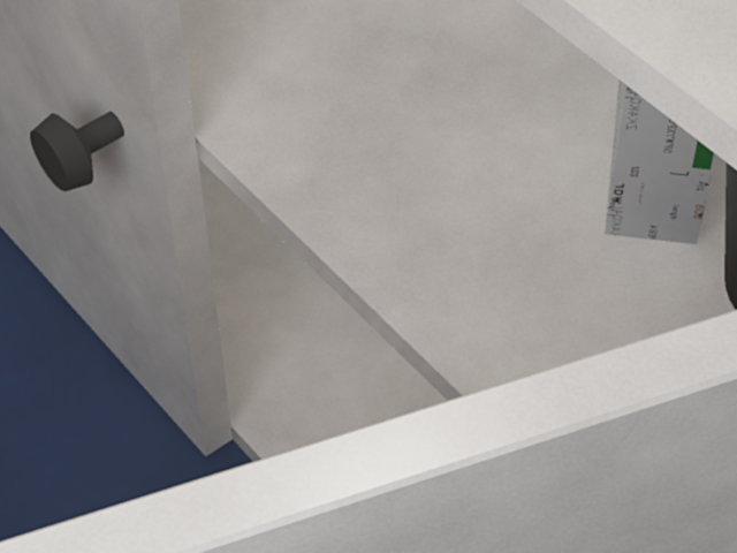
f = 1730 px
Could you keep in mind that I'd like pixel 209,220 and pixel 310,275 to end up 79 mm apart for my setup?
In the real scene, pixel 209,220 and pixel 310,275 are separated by 58 mm, point to point.
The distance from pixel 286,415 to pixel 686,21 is 391 mm.
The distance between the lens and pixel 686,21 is 371 mm.
